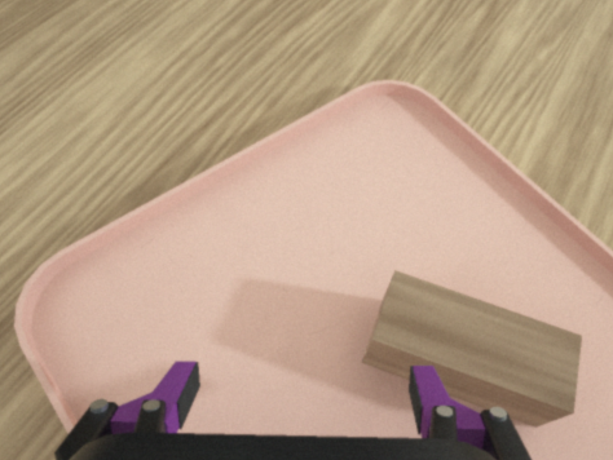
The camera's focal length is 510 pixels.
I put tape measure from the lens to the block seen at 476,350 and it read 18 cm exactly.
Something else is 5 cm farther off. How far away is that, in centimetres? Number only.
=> 23
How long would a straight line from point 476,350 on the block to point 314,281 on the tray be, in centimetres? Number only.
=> 7.7
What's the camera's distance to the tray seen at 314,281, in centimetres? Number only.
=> 22.6
